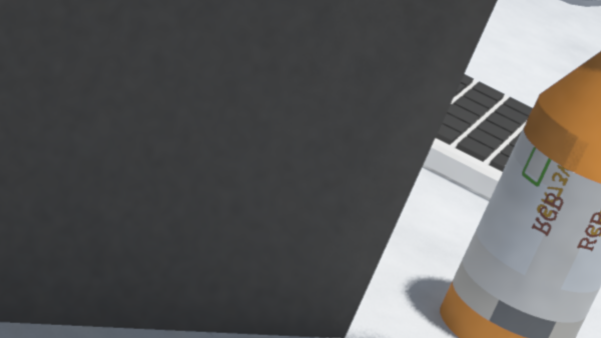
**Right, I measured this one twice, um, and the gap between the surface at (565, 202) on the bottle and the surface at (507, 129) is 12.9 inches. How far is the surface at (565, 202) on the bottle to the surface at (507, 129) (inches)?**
12.9 inches

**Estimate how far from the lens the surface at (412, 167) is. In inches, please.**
51 inches

